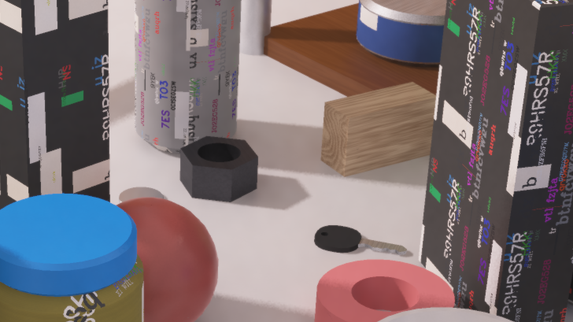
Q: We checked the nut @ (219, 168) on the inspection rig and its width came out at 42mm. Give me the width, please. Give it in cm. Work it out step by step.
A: Real span ≈ 4.2 cm (from the question)
Answer: 4.2 cm
